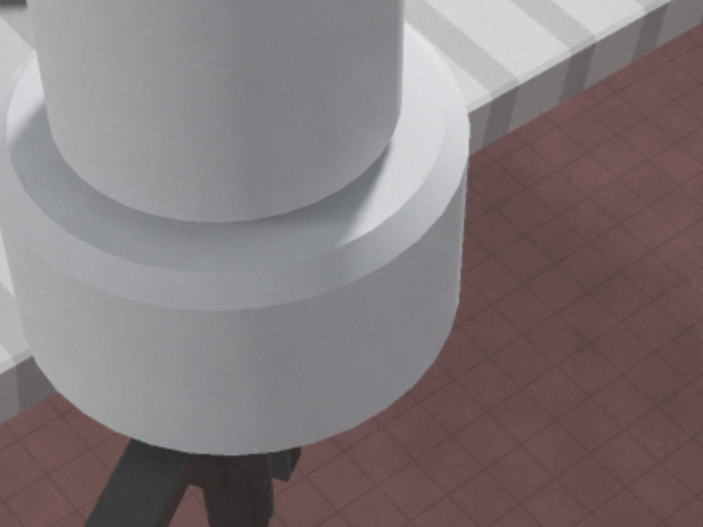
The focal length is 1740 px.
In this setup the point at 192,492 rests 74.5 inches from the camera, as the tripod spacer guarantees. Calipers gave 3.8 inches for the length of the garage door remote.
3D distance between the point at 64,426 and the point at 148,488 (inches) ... 64.5
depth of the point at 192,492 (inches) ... 74.5
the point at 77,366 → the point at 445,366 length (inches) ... 68.2
